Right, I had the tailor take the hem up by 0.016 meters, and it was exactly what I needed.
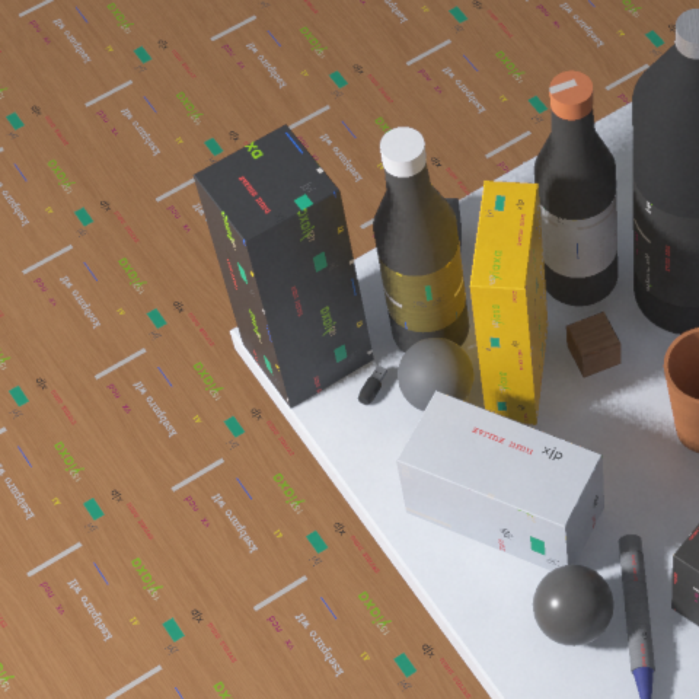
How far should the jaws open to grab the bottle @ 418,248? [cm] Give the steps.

Depth ≈ 155.6 cm
Edges: (376, 243), (457, 233)
Size in the image = √((457 − 376)² + (243 − 233)²) = 82 px
Focal length ≈ 2190 px
Real size = depth × size in the image / focal length = 155.6 × 82 / 2190 = 5.8 cm
